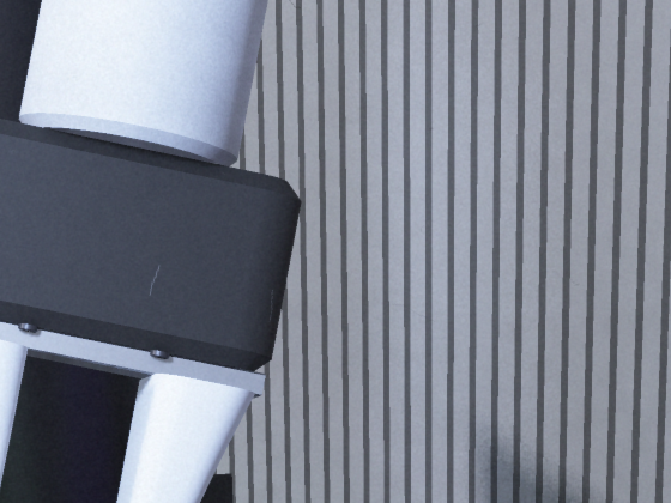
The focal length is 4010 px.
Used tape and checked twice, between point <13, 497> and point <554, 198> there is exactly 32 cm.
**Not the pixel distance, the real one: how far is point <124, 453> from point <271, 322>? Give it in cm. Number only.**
25.7

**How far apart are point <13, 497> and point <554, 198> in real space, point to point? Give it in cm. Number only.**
32

